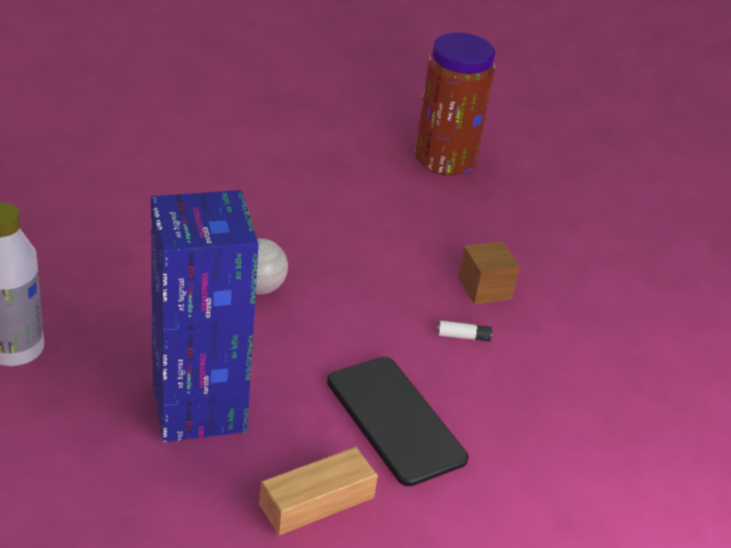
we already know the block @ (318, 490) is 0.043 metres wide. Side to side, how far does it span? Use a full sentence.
Measured across, the block @ (318, 490) comes to 0.043 metres.
